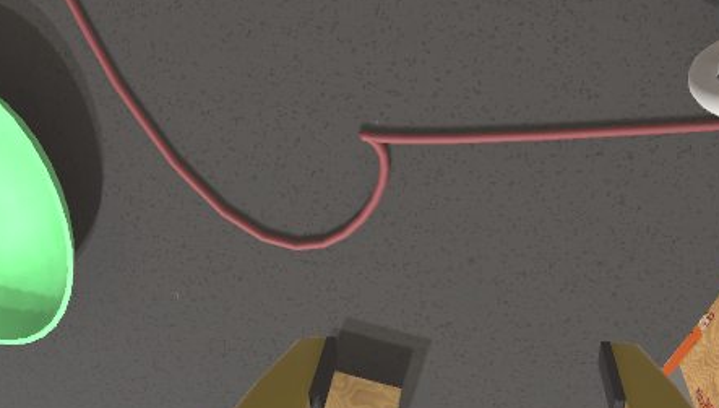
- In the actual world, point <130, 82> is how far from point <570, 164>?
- roughly 19.6 cm
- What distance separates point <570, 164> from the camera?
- roughly 26.8 cm
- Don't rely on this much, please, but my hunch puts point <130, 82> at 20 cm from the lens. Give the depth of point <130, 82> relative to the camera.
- roughly 28.9 cm
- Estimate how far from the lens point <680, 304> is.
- roughly 28.6 cm
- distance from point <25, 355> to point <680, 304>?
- roughly 37.4 cm
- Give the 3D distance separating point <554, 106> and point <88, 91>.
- roughly 20.9 cm
